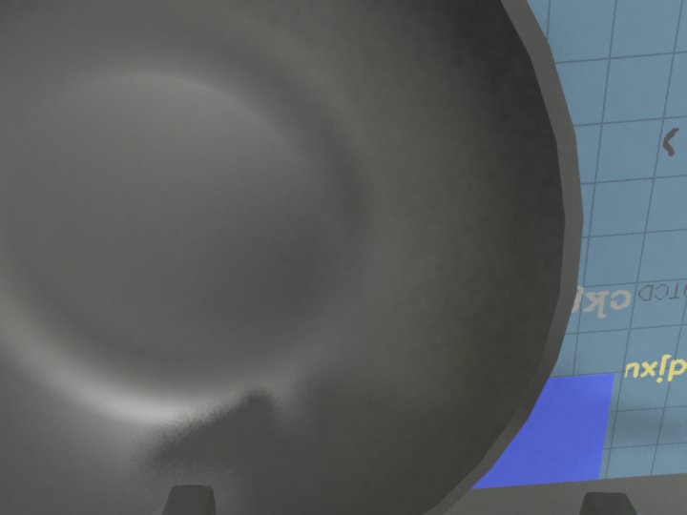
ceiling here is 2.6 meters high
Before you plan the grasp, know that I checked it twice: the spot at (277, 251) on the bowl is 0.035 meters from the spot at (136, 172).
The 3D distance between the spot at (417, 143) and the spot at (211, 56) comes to 0.045 meters.
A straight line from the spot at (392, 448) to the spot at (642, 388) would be 0.076 meters long.
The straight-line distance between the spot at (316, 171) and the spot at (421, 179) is 0.023 meters.
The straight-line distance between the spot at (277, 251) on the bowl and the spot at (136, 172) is 0.035 meters.
